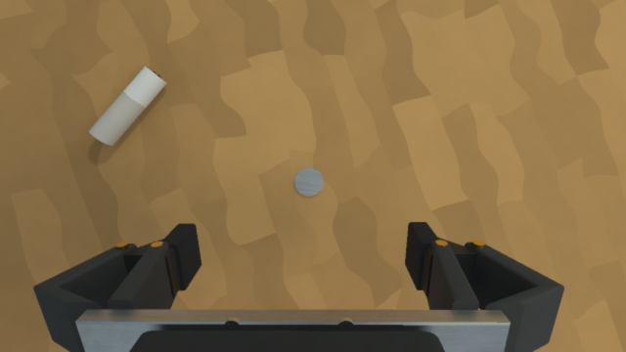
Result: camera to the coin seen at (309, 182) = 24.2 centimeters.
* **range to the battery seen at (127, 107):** 22.3 centimeters
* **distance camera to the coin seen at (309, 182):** 24.2 centimeters
